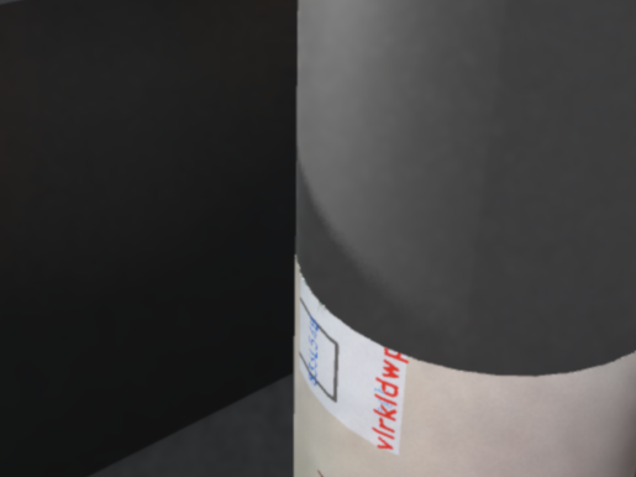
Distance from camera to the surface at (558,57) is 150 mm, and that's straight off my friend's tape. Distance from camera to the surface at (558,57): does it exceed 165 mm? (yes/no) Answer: no
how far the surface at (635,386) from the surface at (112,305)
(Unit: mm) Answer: approximately 166 mm
